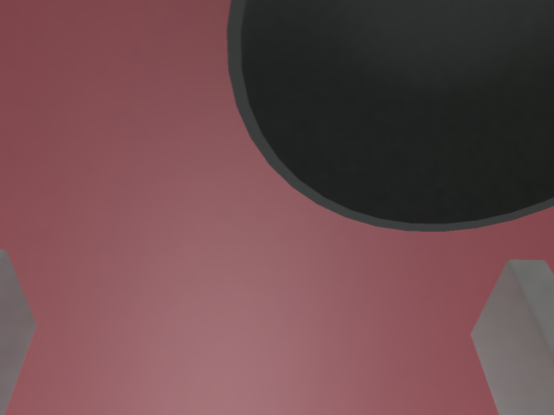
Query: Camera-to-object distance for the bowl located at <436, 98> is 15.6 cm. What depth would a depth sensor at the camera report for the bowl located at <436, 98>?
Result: 15.6 cm
